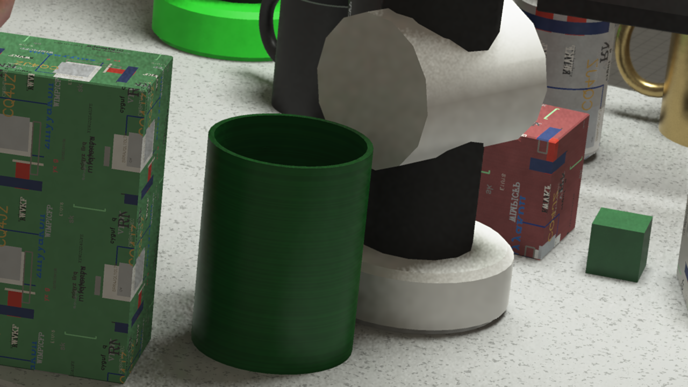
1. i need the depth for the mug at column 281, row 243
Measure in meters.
about 1.46 meters
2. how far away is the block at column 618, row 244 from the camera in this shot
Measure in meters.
about 1.65 meters
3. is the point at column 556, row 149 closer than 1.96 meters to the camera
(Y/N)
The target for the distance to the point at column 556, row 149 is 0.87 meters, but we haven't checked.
Y
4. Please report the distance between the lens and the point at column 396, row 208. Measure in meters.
about 1.55 meters
